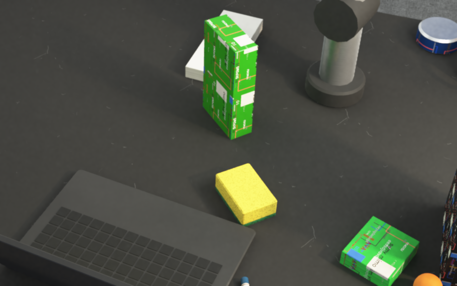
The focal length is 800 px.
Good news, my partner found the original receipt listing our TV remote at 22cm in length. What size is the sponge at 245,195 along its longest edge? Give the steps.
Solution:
Distance from the camera ~ 121.4 cm
Opposite edges: (229, 170), (263, 220)
Size in the image = sqrt((263 - 229)**2 + (220 - 170)**2) = 60 px
True size = distance from the camera * size in the image / focal length = 121.4 * 60 / 800 = 9.1 cm
